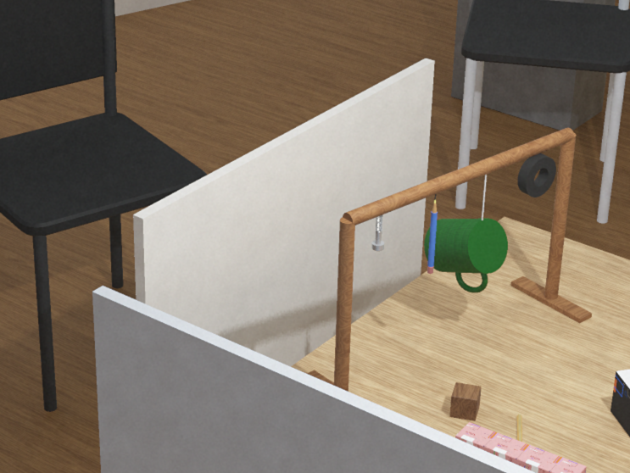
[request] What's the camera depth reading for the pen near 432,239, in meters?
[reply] about 2.56 metres
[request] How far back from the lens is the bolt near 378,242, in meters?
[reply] about 2.49 metres
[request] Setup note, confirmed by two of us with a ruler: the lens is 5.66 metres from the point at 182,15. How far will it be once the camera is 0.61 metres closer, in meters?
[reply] 5.05 metres
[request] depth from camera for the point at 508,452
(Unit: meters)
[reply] about 2.4 metres
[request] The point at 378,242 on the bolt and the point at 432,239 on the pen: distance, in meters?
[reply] about 0.12 metres
